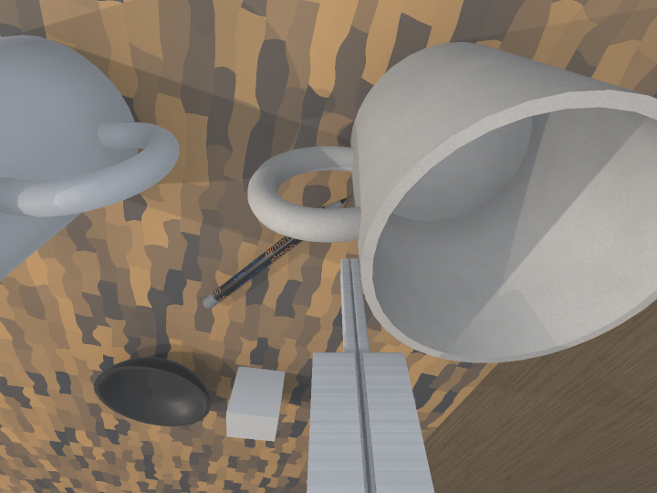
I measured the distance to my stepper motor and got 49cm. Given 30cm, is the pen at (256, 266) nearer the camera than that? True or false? true
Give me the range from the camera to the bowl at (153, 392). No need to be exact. approx. 28cm
